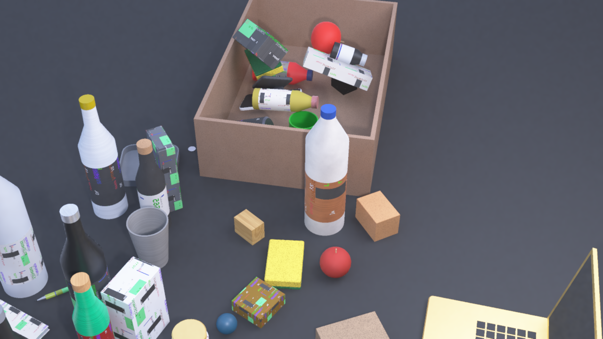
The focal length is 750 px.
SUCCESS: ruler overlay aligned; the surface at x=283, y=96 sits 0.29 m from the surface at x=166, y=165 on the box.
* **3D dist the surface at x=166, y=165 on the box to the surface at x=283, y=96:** 0.29 m
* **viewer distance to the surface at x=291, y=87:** 1.7 m
